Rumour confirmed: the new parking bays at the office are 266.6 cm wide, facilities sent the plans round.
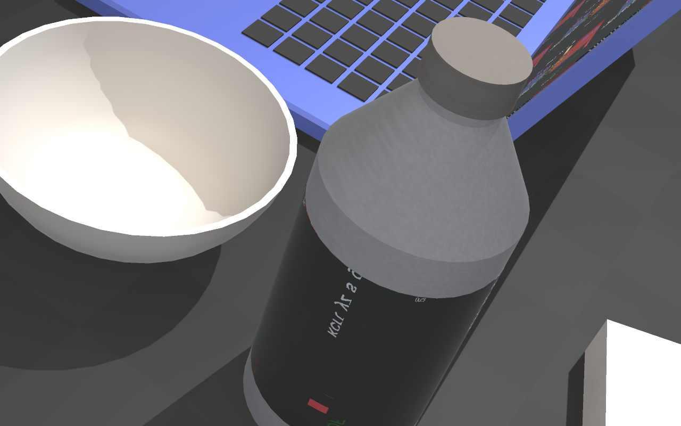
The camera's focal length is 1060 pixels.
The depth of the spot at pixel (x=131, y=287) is 41.9 cm.
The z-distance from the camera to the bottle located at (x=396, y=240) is 30.5 cm.
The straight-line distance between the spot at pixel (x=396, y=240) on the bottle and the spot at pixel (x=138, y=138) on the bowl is 20.2 cm.
